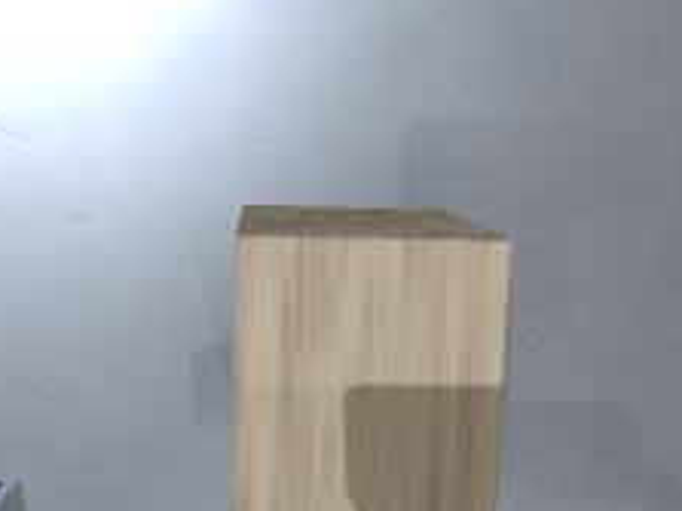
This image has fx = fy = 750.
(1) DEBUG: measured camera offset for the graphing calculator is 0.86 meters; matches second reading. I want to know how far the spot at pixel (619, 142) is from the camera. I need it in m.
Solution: 0.215
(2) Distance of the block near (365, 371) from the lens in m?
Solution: 0.153
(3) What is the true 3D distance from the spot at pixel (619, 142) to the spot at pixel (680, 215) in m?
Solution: 0.031
